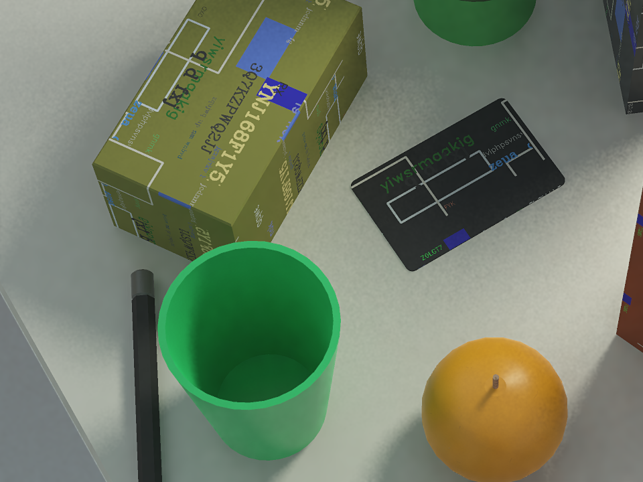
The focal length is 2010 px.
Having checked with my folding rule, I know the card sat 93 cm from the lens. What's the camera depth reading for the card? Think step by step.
Depth ≈ 93.0 cm, as given
There's nothing to calculate: the depth is 93.0 cm.
